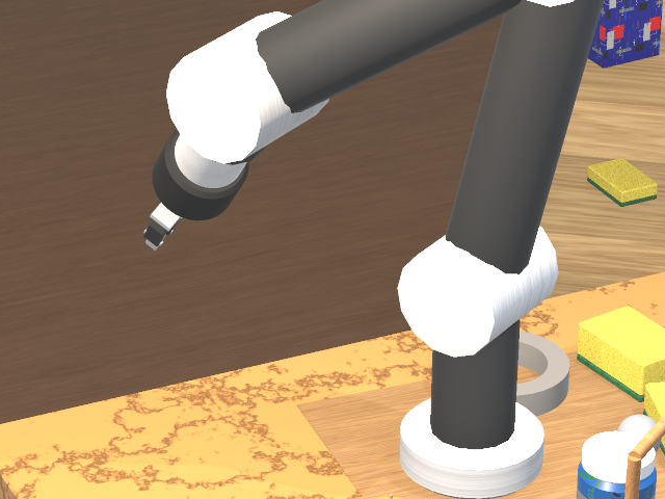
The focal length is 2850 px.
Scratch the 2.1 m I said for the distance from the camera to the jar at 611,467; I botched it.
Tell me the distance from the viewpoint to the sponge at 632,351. 2.45 m
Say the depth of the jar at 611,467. 2.16 m
